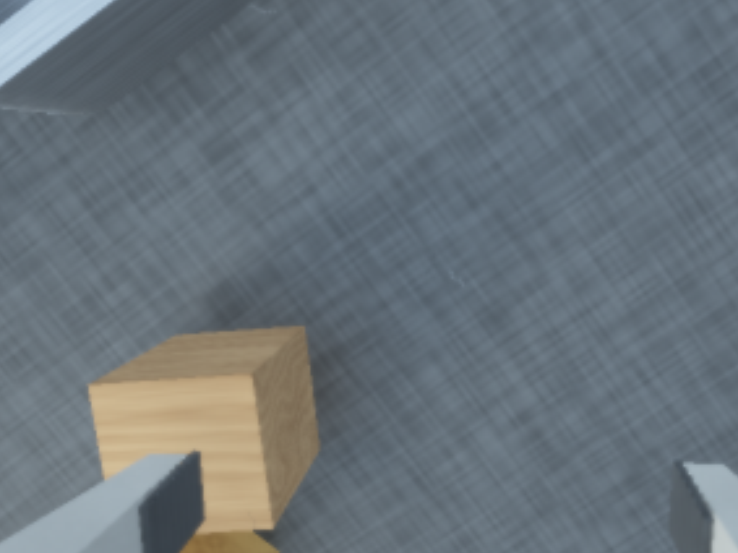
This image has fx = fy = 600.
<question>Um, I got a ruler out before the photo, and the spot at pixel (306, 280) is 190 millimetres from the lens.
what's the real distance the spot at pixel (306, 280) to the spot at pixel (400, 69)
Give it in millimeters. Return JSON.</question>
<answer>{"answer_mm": 69}</answer>
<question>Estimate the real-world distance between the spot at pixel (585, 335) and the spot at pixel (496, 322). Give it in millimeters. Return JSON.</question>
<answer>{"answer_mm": 27}</answer>
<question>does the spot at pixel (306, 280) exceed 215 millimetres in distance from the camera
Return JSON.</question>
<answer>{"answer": false}</answer>
